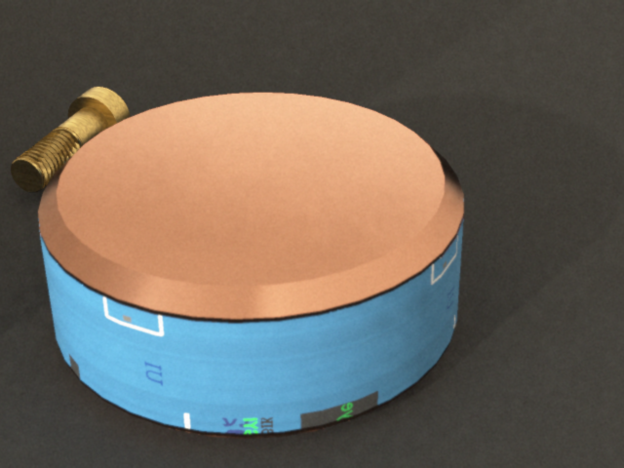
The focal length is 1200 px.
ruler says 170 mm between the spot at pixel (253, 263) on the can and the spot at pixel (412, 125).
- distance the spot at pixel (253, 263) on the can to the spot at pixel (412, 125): 170 mm
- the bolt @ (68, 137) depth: 393 mm
